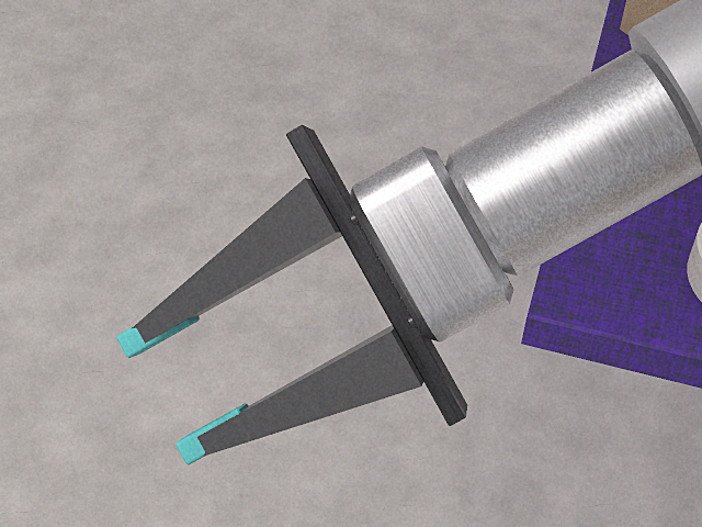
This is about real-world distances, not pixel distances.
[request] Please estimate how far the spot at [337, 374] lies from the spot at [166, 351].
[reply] Around 126.1 centimetres
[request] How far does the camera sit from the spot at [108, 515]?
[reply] Around 144.6 centimetres
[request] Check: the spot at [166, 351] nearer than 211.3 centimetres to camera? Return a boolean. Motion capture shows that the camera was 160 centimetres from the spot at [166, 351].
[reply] True
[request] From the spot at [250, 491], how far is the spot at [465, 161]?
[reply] Around 115.2 centimetres
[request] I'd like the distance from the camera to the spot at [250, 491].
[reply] Around 146.9 centimetres
